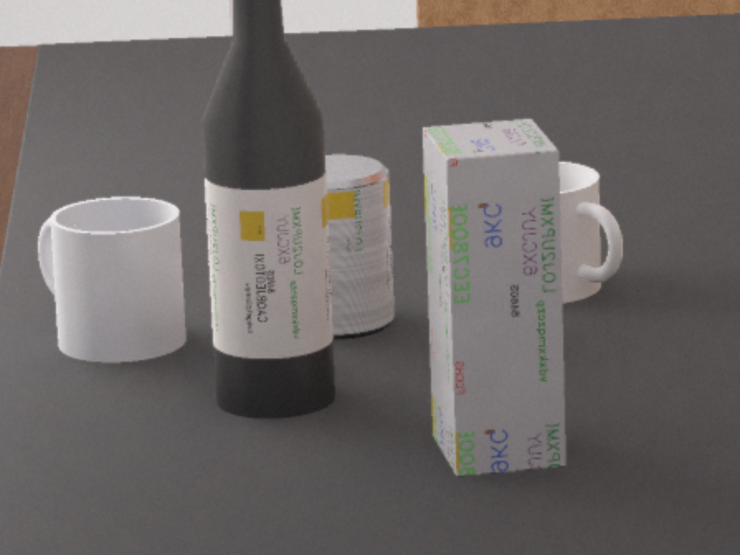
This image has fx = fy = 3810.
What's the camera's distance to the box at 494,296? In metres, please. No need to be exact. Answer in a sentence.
I'd estimate 2.3 meters.
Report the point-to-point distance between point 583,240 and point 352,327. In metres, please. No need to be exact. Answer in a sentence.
It comes to 0.2 meters.
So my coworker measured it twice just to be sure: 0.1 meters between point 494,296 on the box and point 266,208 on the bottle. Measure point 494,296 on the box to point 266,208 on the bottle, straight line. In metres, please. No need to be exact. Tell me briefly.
According to the information above, 0.1 meters.
